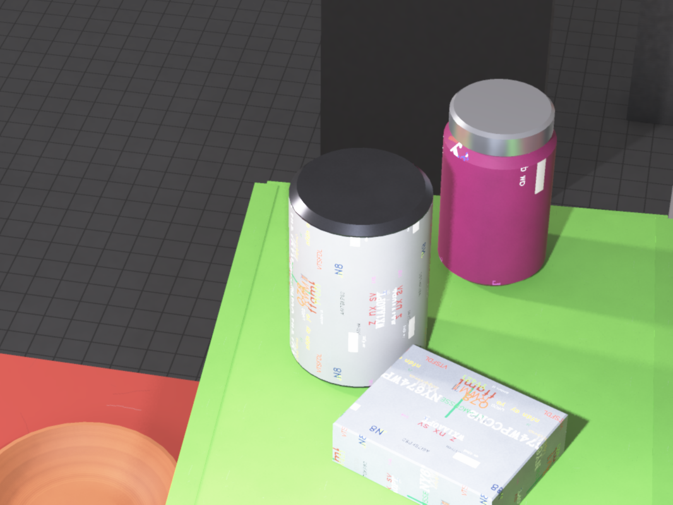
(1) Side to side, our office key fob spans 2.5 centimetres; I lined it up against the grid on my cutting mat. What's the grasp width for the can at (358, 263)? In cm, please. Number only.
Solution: 7.3
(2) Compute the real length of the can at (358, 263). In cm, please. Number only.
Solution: 12.6
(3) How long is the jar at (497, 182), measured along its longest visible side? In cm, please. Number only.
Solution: 11.5
